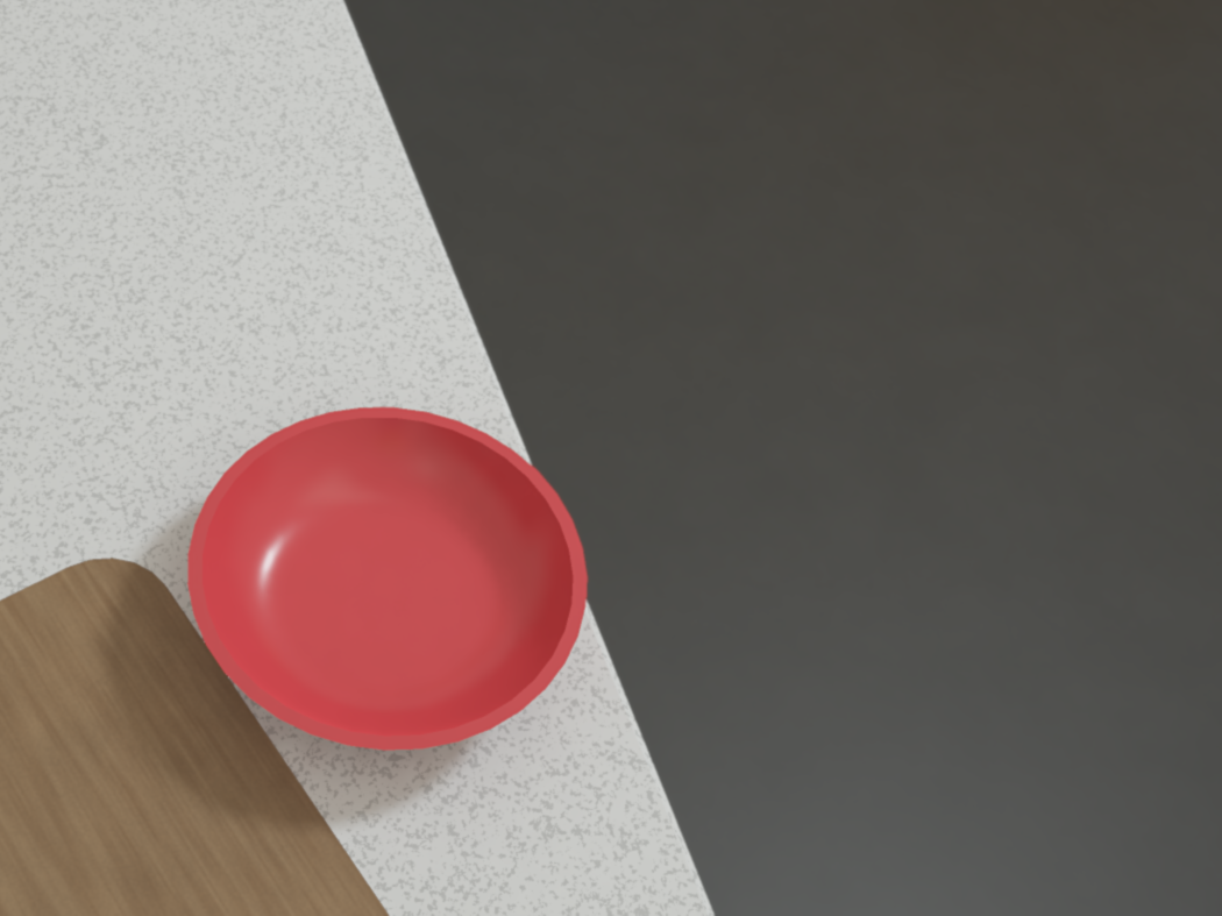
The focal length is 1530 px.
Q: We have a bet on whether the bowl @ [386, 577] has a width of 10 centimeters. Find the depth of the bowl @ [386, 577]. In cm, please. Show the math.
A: Physical span ≈ 8.4 cm
Edges: (187, 579), (585, 579)
Span in pixels = 585 - 187 = 398 px
Depth = focal length × physical span / span in pixels = 1530 × 8.4 / 398 = 32.3 cm
